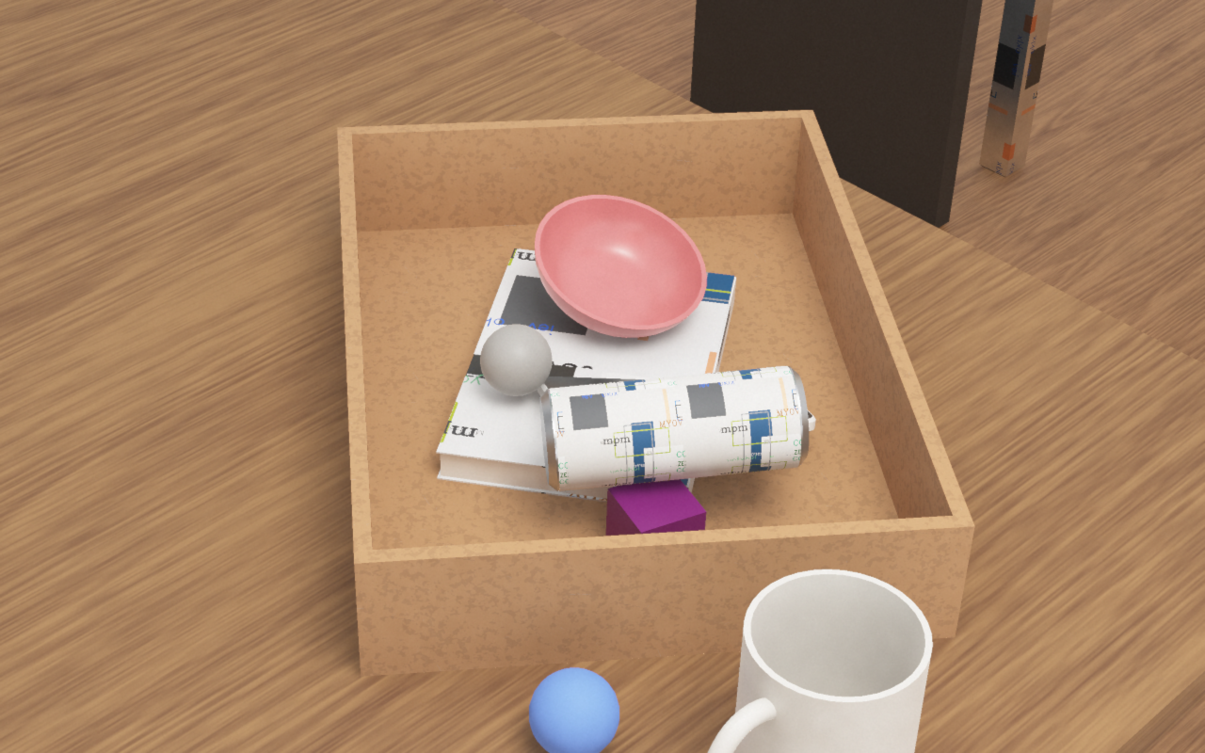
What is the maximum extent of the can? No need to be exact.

Maybe 14 centimetres.

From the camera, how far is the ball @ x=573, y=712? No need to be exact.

The ball @ x=573, y=712 sits about 97 centimetres away.

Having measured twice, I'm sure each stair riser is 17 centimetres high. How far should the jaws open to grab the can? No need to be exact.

I'd say 5 centimetres.

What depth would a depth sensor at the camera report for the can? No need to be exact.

It's 107 centimetres away.

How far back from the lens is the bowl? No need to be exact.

Maybe 126 centimetres.

